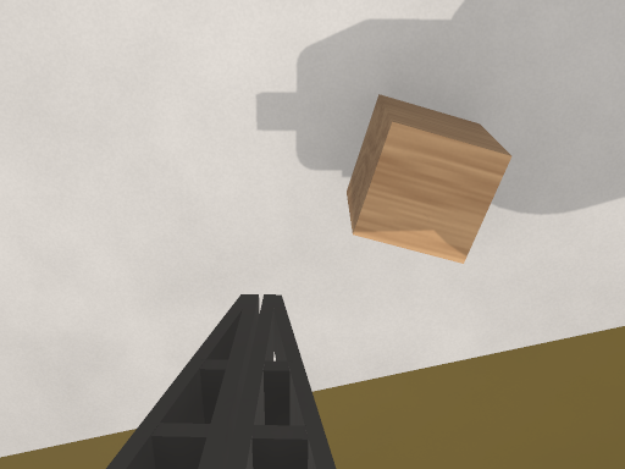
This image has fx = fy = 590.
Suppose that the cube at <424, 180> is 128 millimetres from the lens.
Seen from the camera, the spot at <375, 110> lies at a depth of 146 millimetres.
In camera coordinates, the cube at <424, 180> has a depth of 128 millimetres.
